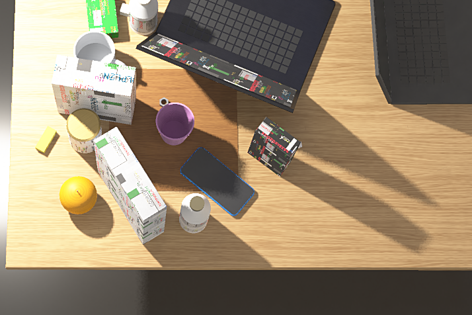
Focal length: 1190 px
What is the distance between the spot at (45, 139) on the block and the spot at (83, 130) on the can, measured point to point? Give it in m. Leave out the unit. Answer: 0.13
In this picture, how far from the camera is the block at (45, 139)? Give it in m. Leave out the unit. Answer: 2.63
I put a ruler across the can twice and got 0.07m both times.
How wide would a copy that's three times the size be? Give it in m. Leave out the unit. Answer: 0.21
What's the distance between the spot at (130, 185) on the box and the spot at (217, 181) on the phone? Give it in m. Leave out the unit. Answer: 0.33
